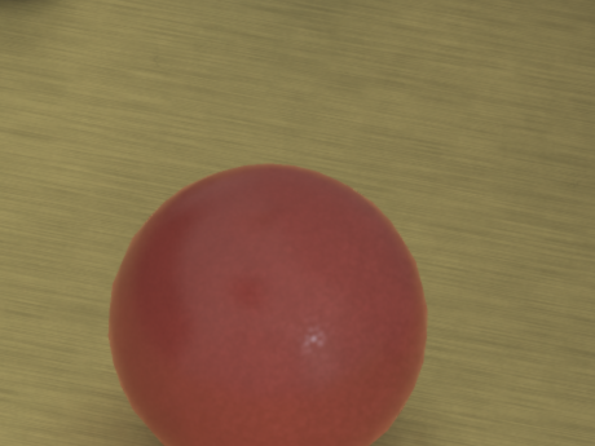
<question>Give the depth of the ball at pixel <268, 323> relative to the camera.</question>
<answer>approximately 29.2 inches</answer>
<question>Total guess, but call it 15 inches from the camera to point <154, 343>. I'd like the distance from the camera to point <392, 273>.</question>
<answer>approximately 29.8 inches</answer>
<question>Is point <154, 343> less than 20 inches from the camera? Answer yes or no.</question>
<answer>no</answer>
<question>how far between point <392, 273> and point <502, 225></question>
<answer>approximately 3.7 inches</answer>
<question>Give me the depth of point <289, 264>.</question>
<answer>approximately 29.3 inches</answer>
